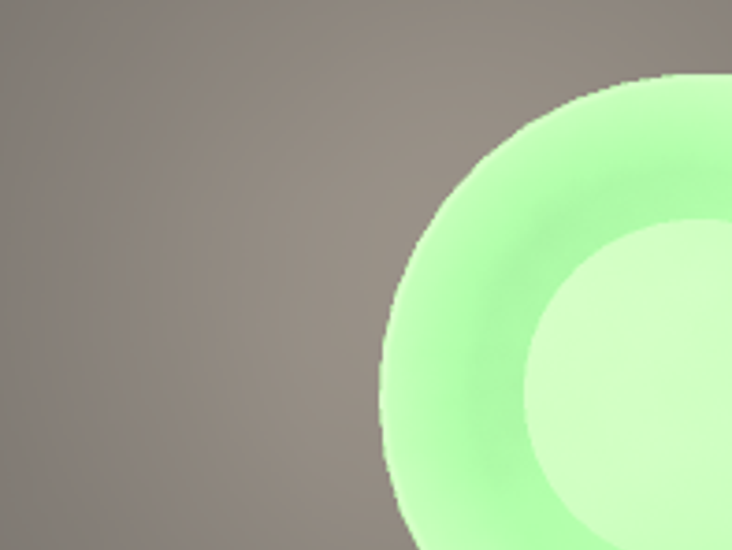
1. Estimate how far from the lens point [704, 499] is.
0.37m.
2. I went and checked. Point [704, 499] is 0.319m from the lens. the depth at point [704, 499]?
0.319m.
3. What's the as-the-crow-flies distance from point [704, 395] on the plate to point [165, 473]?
0.155m.
